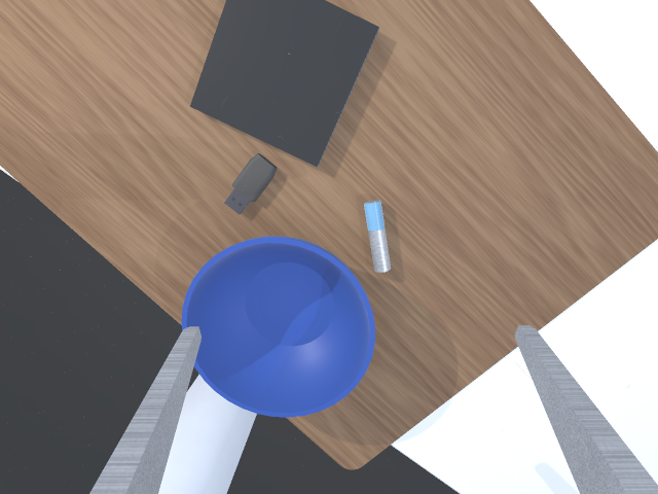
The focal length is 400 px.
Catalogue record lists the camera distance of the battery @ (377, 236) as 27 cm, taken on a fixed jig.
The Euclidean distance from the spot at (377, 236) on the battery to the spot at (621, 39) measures 18.8 cm.
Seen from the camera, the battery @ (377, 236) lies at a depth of 27 cm.
